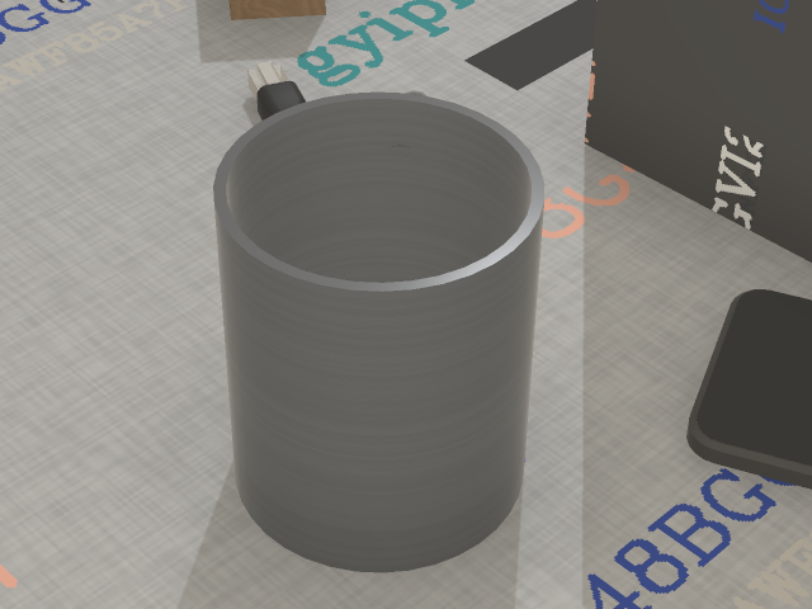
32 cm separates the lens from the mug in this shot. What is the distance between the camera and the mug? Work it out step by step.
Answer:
Distance from the camera = 32.0 cm, as given
There's nothing to calculate: the depth is 32.0 cm.
